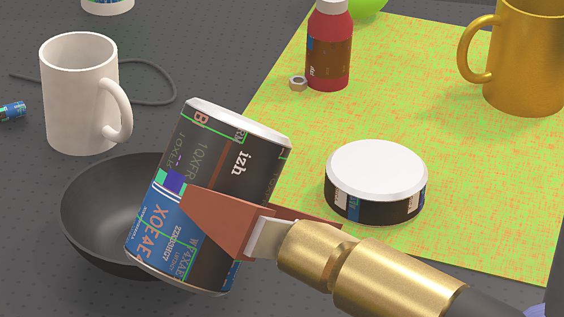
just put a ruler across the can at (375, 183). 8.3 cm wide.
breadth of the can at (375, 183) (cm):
8.3
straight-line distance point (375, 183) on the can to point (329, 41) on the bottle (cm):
19.4
